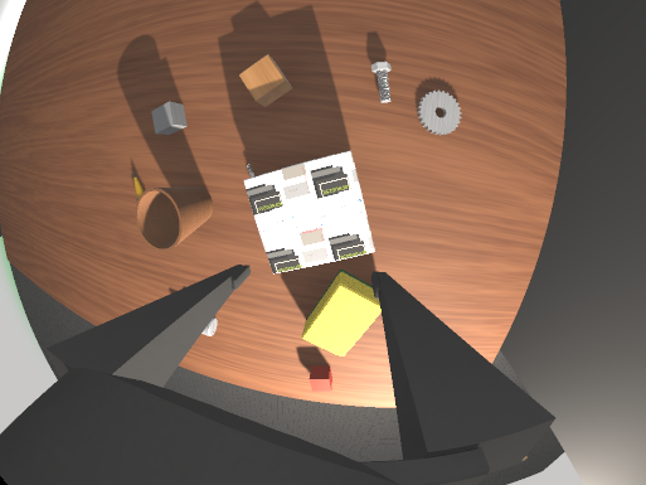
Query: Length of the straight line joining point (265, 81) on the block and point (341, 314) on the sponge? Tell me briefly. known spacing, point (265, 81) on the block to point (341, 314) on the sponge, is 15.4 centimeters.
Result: Straight line: 15.4 centimeters.
